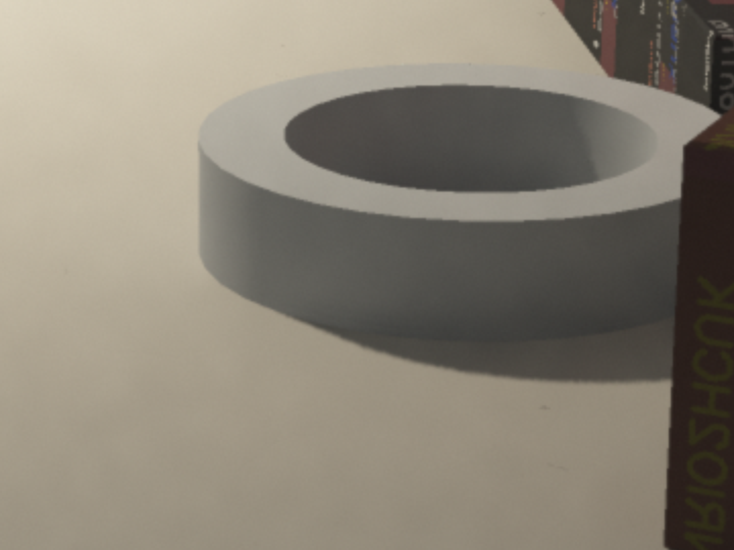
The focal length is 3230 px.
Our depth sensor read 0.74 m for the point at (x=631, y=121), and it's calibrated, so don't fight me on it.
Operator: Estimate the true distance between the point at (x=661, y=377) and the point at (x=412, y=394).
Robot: 0.052 m
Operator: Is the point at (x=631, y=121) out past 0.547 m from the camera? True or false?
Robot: true
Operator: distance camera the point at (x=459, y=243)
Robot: 0.665 m
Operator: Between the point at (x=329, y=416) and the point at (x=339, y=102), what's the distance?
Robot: 0.136 m
